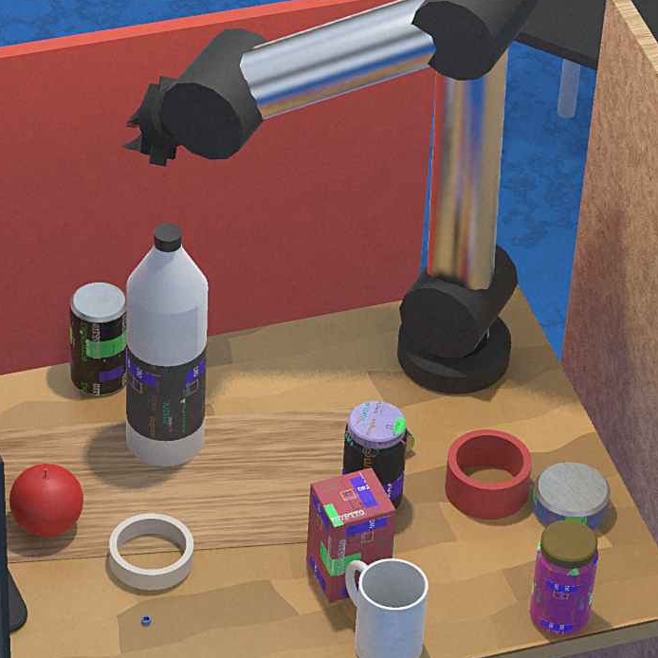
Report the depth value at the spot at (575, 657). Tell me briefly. Maybe 4.25 meters.
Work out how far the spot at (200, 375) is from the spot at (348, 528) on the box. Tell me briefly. Close to 0.27 meters.
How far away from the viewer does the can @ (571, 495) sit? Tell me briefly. Its depth is about 3.63 meters.
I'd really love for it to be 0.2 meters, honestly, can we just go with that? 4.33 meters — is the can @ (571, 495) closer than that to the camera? Yes.
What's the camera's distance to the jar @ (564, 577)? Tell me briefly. Maybe 3.46 meters.
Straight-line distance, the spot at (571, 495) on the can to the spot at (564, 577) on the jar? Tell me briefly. 0.19 meters or so.
